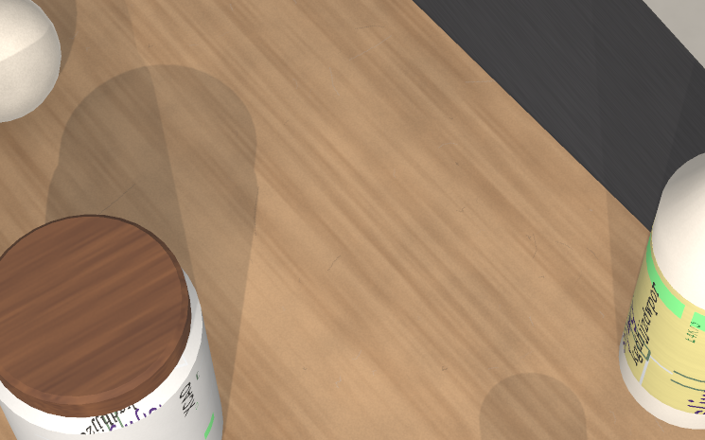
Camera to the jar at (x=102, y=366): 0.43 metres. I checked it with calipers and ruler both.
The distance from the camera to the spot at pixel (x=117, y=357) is 0.43 metres.
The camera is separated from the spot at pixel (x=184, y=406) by 0.45 metres.
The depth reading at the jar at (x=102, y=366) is 0.43 metres.
